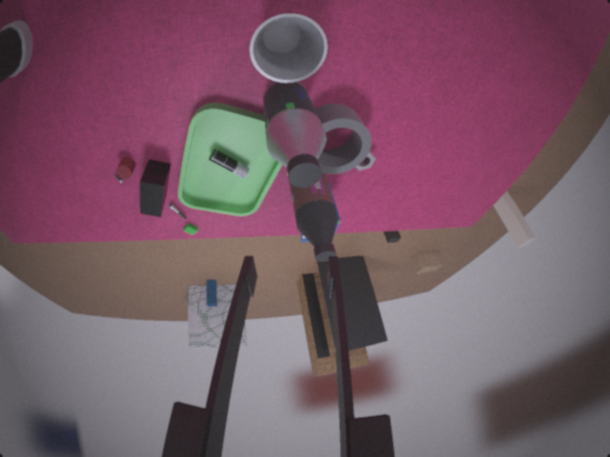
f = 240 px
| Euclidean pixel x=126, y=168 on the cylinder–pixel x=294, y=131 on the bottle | 0.304 m. |
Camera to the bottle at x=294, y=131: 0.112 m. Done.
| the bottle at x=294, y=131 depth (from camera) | 0.112 m. |
